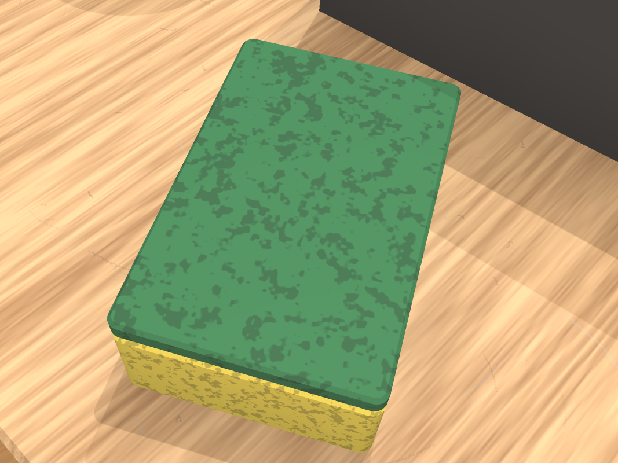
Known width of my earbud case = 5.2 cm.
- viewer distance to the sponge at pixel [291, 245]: 17.7 cm
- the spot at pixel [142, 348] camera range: 16.8 cm
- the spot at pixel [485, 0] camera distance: 23.2 cm
